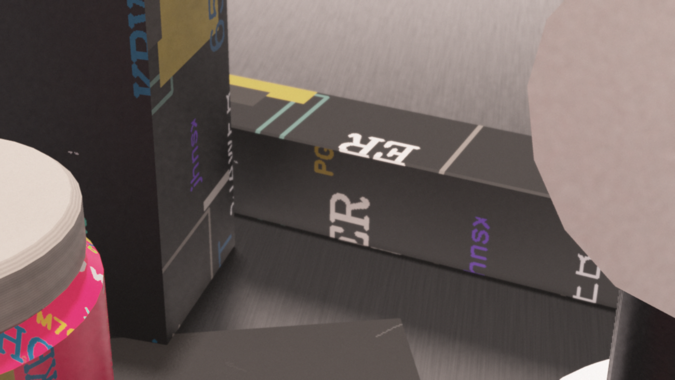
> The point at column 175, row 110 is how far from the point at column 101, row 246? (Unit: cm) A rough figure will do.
5 cm
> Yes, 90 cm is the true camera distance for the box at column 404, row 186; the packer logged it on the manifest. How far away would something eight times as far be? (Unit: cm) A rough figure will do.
720 cm
